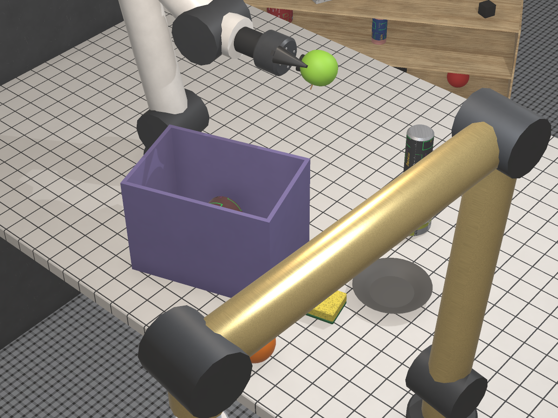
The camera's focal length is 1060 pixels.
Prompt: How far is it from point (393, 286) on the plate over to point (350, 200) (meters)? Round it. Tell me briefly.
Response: Just about 0.3 meters.

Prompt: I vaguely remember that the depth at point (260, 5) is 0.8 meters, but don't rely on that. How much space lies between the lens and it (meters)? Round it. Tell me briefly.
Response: 3 meters or so.

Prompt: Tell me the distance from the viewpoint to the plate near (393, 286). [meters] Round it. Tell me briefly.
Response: It's roughly 2 meters from the lens.

